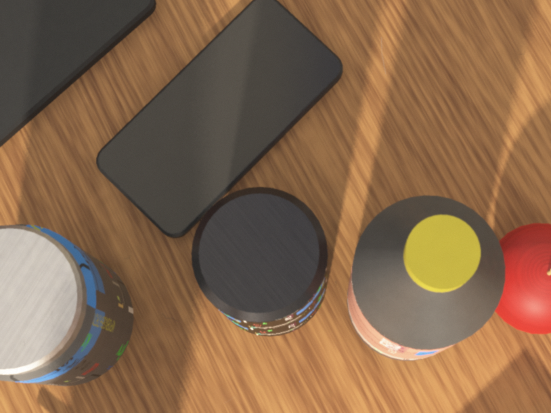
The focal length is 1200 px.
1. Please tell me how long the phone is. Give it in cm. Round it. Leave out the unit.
15
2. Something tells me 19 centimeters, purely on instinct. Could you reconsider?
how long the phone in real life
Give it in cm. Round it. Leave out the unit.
15
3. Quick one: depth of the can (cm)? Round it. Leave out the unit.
58
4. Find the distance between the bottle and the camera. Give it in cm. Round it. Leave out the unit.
48
